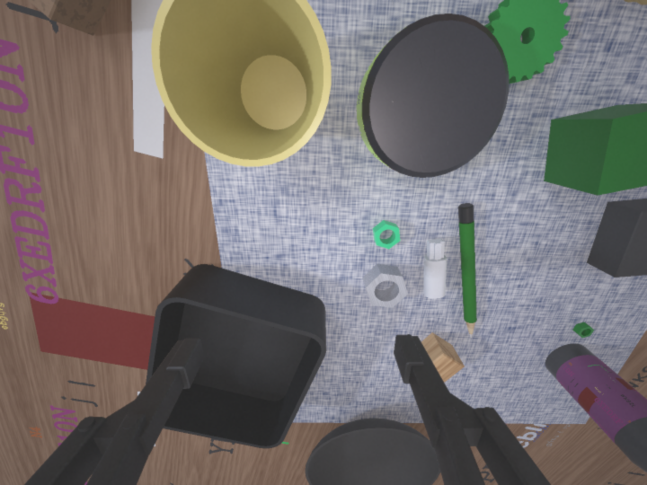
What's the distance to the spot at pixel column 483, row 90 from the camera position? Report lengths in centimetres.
15.2 cm
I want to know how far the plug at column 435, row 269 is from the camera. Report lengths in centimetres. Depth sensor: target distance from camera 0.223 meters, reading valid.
22.3 cm
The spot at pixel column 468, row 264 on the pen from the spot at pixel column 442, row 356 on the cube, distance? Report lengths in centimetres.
8.7 cm
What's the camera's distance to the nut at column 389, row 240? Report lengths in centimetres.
22.3 cm
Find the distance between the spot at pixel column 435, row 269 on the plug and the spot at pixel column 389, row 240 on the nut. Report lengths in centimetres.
4.5 cm
